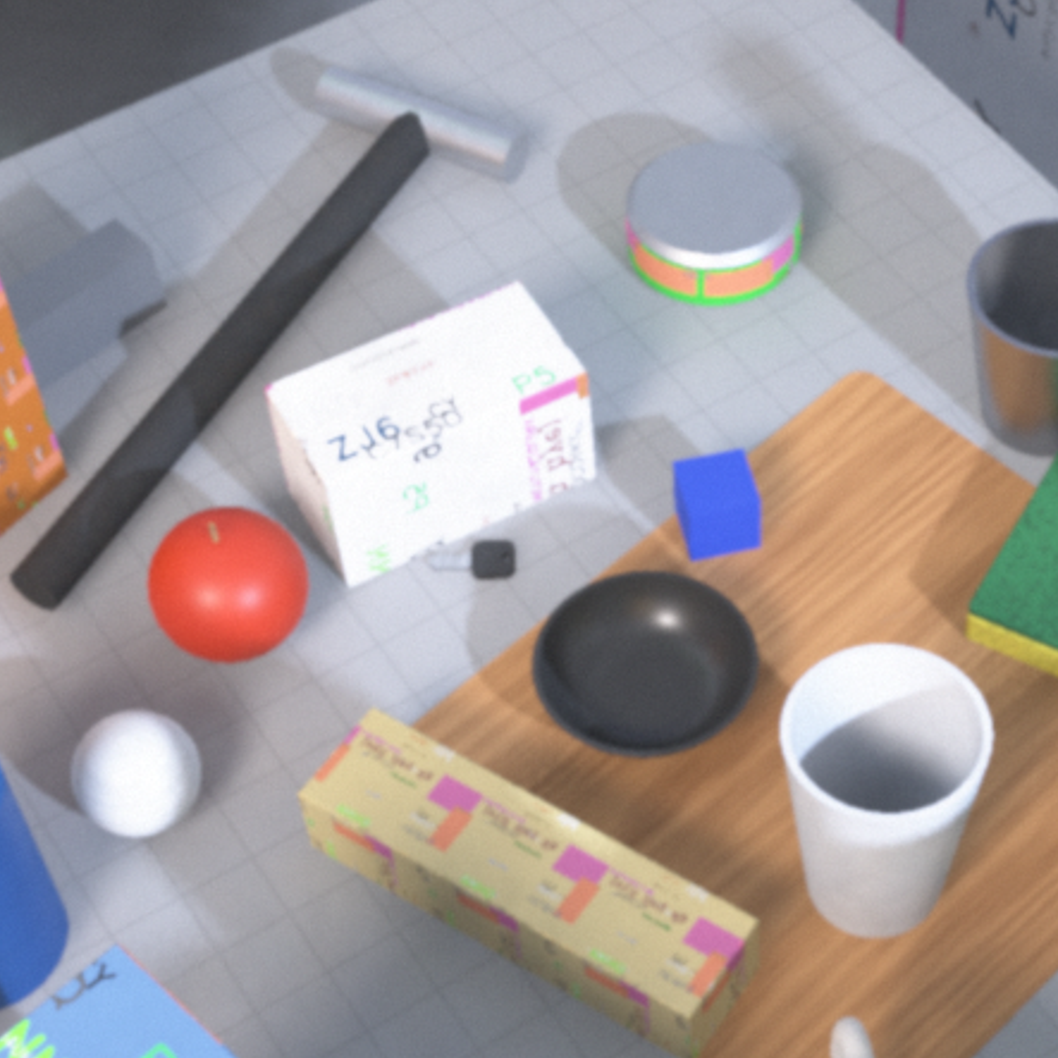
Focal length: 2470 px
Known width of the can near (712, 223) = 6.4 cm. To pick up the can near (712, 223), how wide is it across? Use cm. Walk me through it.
True size ≈ 6.4 cm (from the question)
No estimate is needed, so the answer is 6.4 cm.
